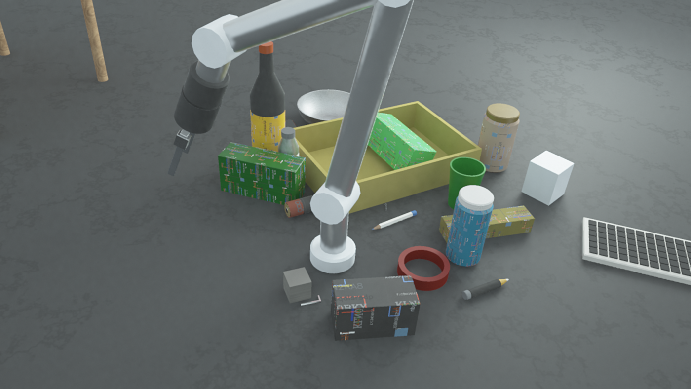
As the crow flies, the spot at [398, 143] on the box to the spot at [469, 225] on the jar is 34 cm.
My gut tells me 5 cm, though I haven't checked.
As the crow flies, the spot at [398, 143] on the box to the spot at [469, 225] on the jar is 34 cm.
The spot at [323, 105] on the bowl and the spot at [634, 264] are 86 cm apart.
